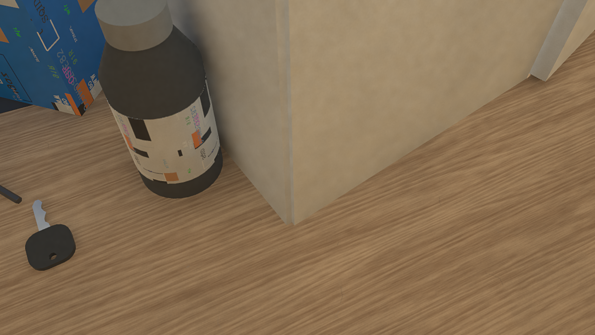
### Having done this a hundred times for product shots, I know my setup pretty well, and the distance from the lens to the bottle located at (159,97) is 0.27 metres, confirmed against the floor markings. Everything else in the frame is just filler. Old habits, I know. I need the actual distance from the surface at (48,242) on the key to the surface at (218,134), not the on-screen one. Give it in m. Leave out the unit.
0.132

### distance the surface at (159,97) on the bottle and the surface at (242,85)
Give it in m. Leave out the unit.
0.045

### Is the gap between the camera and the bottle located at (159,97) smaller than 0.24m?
nope

